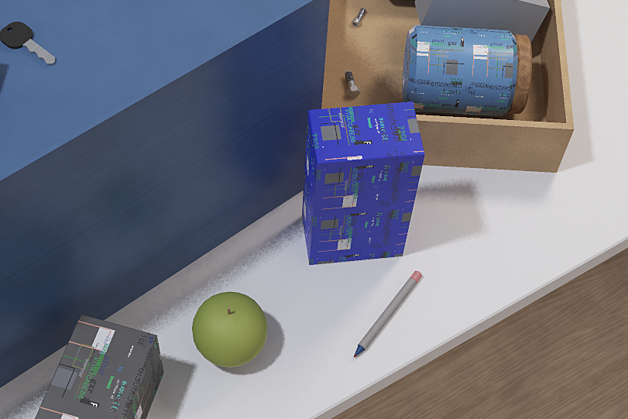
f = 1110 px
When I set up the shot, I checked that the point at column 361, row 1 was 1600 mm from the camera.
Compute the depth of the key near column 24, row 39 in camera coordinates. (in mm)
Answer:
1078
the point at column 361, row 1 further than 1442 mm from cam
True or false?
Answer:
true
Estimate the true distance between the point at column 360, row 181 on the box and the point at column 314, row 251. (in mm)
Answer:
151
